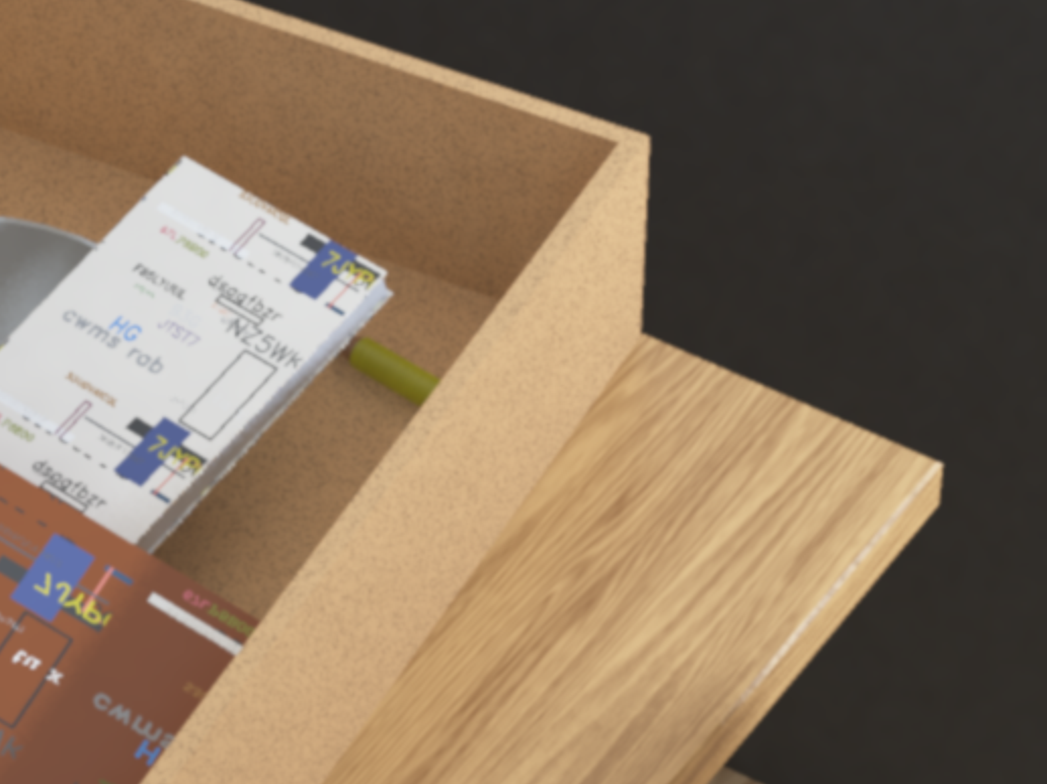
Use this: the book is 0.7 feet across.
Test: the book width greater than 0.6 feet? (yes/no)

yes

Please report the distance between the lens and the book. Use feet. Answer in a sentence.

It's 9.9 feet away.

